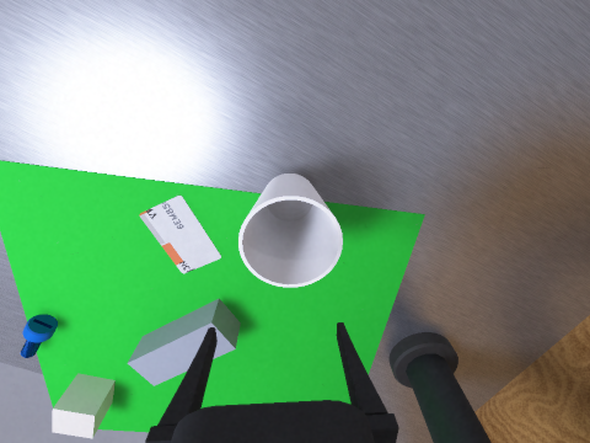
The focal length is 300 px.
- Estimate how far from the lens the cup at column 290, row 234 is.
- 306 millimetres
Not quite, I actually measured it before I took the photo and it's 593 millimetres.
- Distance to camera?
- 593 millimetres
